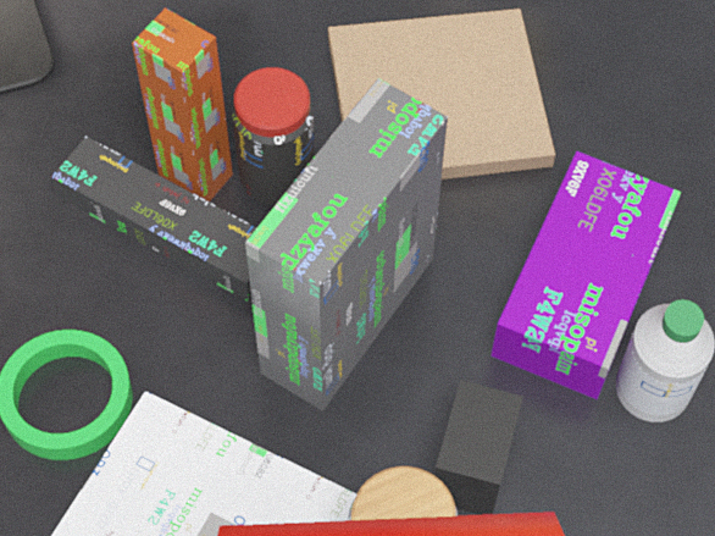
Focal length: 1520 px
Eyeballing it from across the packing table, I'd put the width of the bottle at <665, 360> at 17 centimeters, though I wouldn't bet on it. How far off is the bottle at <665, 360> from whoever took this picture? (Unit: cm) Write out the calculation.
Actual size ≈ 6.0 cm
Edges: (629, 342), (700, 377)
Size in the image = √((700 − 629)² + (377 − 342)²) = 79 px
Depth = focal length × actual size / size in the image = 1520 × 6.0 / 79 = 115.4 cm
